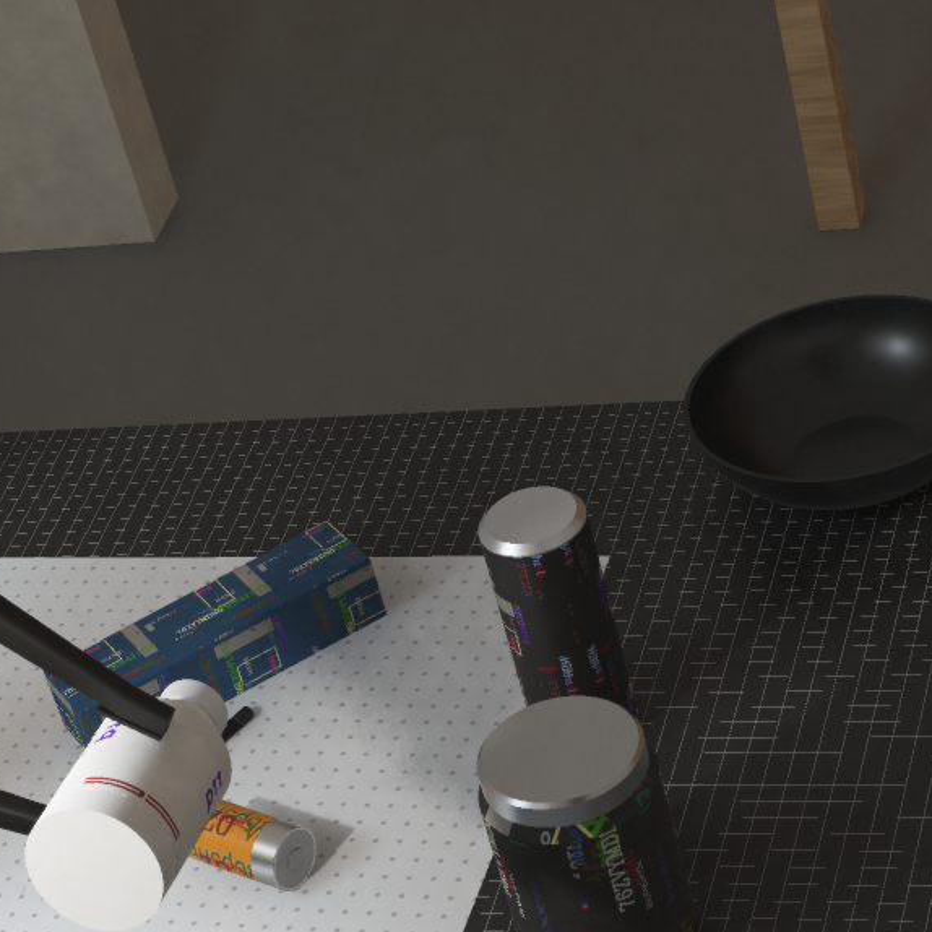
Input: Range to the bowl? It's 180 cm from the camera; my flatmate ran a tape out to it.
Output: 180 cm.
